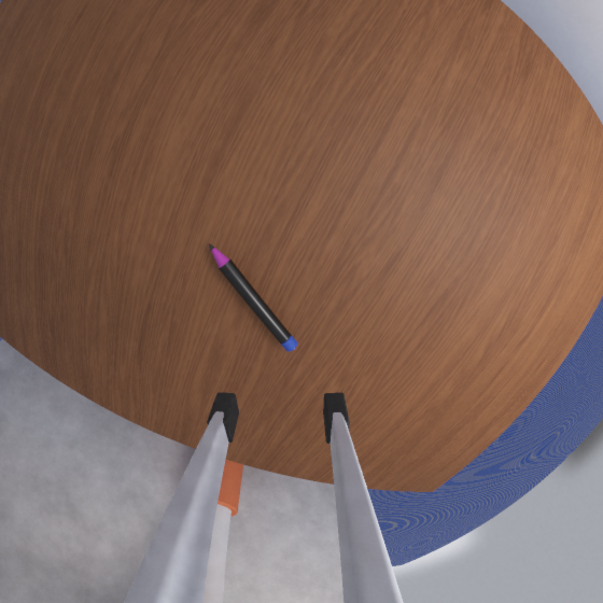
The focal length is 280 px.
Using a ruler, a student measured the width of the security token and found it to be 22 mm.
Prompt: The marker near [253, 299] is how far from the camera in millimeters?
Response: 234

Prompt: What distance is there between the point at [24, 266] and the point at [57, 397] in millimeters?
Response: 433

